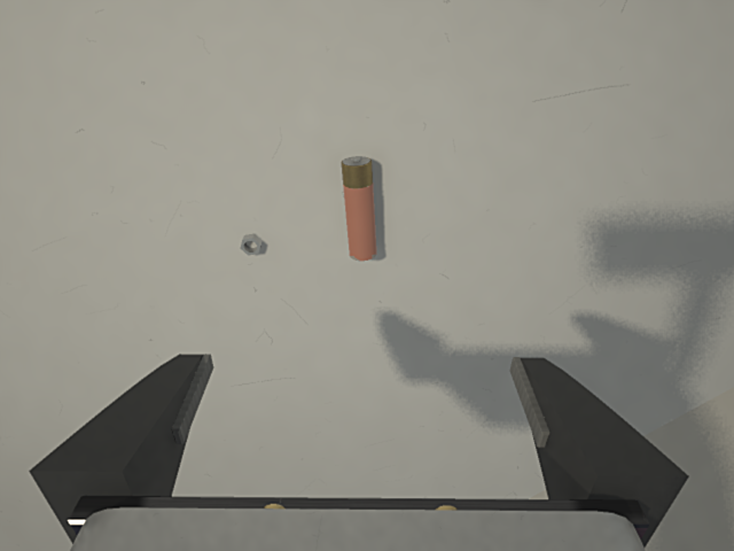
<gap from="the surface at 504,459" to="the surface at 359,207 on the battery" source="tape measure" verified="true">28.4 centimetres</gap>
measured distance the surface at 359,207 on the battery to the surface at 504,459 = 28.4 centimetres
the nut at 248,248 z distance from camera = 30 centimetres
